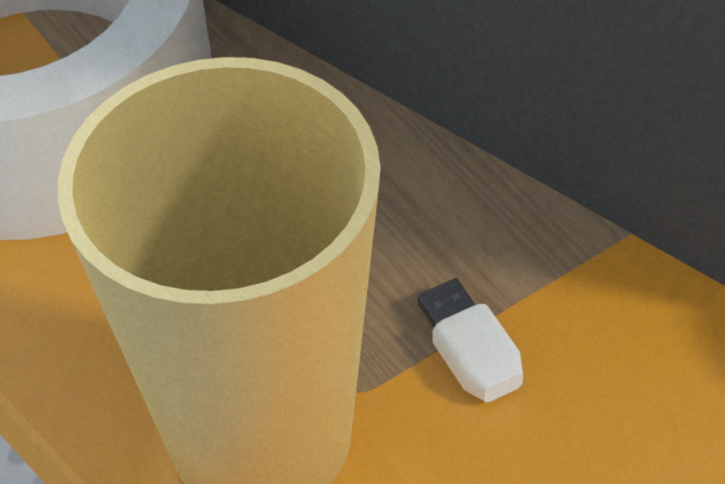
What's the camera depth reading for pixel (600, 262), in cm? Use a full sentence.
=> Relative to the camera, pixel (600, 262) sits at a depth of 43.8 cm.
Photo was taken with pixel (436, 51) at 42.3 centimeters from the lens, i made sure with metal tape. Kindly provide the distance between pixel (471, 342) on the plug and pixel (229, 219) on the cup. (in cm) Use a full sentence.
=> As the crow flies, pixel (471, 342) on the plug to pixel (229, 219) on the cup is 7 cm.
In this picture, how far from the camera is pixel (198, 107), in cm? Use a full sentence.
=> Measured from the camera, pixel (198, 107) is 33.3 cm away.
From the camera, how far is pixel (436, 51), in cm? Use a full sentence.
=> The range from the camera to pixel (436, 51) is 42.3 cm.
